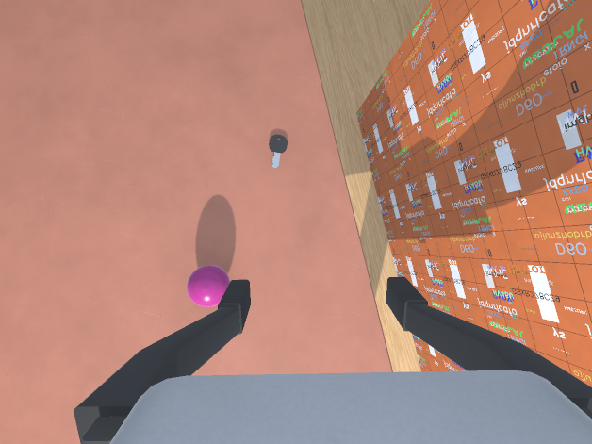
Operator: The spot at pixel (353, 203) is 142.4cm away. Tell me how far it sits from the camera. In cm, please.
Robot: 142.4
